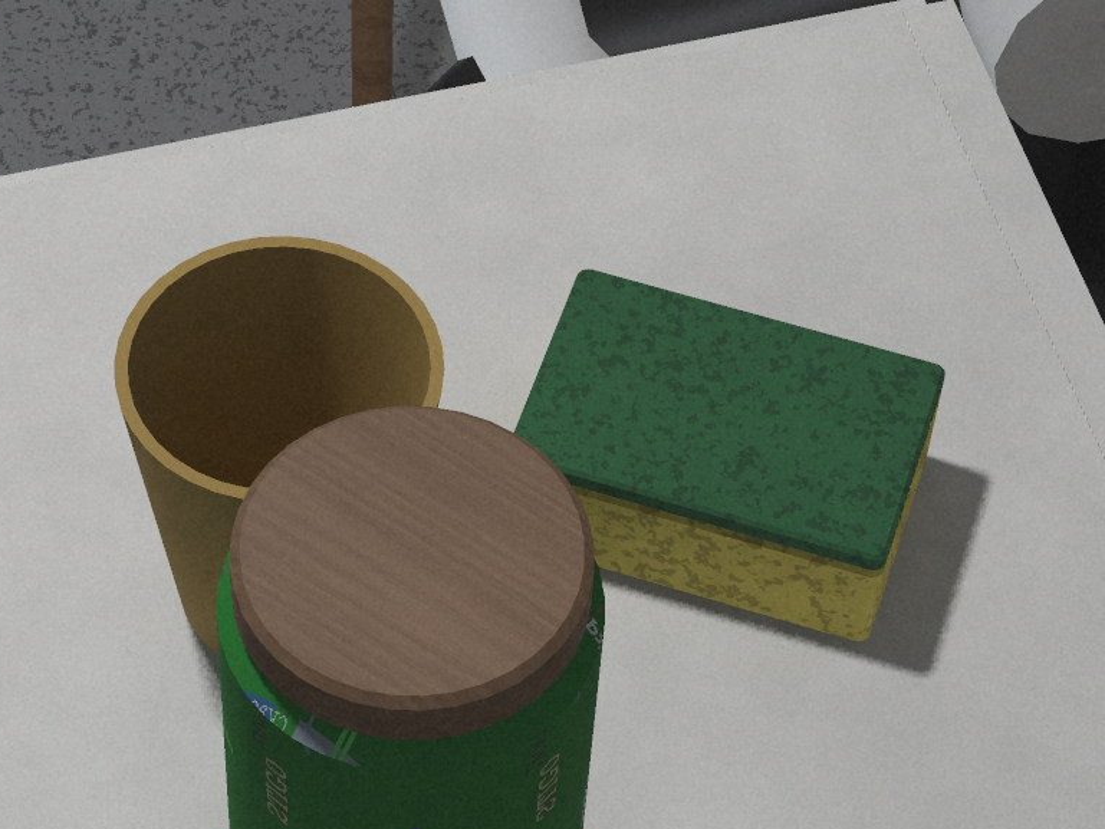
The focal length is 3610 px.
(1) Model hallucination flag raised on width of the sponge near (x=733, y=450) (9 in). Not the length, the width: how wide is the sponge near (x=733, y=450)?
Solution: 4 in
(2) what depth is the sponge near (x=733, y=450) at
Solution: 33 in
